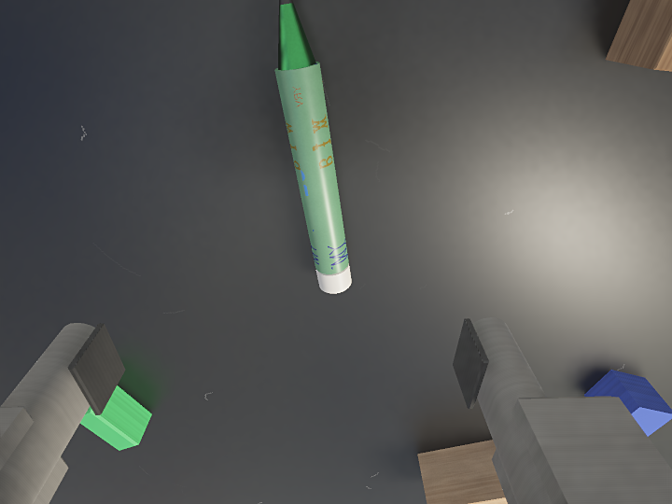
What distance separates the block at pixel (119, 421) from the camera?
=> 0.252 m.
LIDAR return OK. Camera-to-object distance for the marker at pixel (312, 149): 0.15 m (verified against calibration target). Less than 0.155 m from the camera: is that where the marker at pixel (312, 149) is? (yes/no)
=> Yes.
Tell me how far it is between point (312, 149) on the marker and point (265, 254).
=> 0.068 m.
